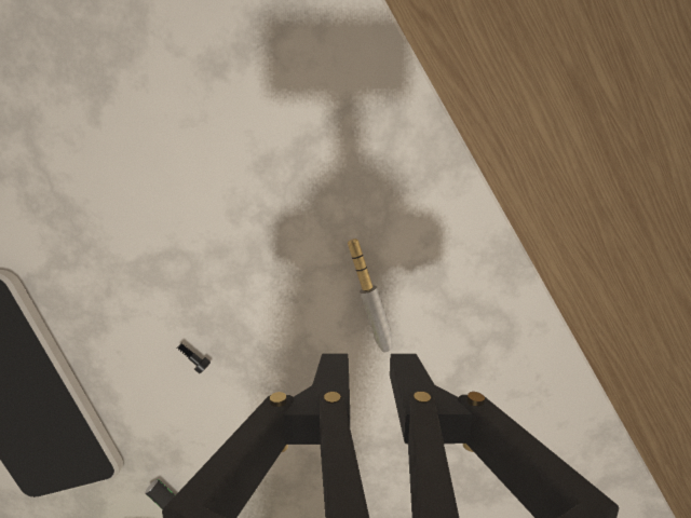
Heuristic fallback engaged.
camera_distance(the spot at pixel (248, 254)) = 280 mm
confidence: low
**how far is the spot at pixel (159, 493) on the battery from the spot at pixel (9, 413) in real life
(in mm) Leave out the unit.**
106

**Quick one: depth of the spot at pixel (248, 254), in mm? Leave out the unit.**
210

